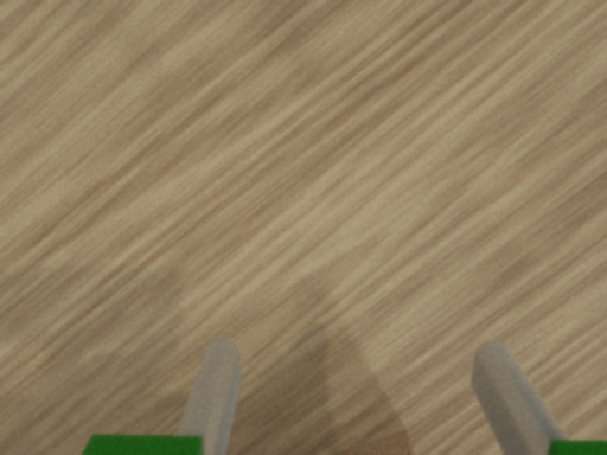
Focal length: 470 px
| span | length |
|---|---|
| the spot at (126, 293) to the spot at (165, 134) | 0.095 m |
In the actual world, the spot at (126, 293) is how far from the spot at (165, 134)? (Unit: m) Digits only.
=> 0.095
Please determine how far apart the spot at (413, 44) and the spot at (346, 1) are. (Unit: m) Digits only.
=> 0.043
